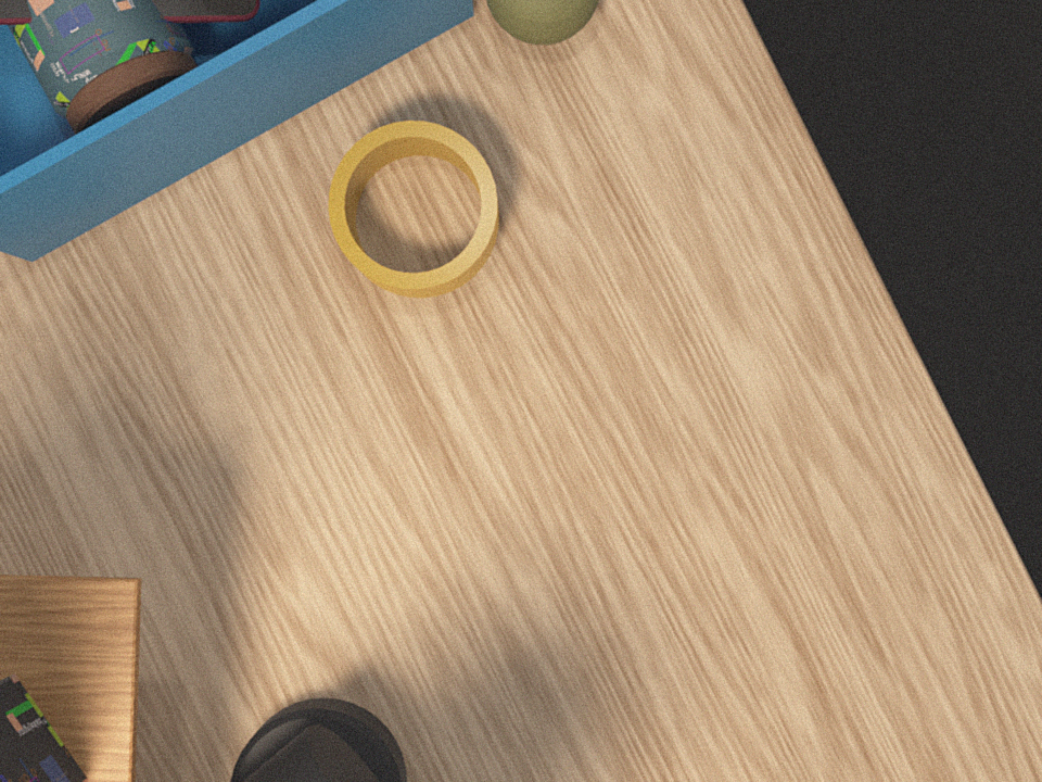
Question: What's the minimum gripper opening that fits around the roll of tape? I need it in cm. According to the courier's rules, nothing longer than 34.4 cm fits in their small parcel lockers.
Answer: 9.8

